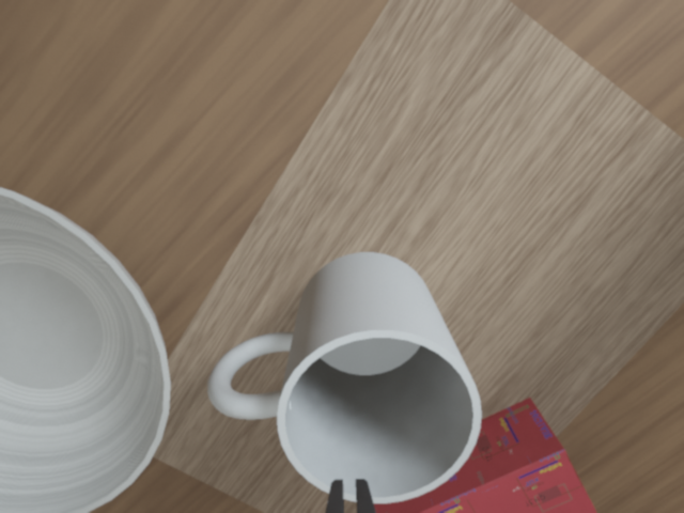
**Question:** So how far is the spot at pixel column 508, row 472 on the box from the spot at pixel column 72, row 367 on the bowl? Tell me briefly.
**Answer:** Just about 247 millimetres.

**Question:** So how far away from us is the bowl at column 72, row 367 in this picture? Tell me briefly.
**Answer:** Estimated at 269 millimetres.

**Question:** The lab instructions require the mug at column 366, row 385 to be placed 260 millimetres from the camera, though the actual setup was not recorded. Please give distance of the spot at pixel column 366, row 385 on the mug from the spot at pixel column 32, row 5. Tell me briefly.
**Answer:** Roughly 249 millimetres.

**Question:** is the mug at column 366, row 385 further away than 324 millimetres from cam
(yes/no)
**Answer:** no

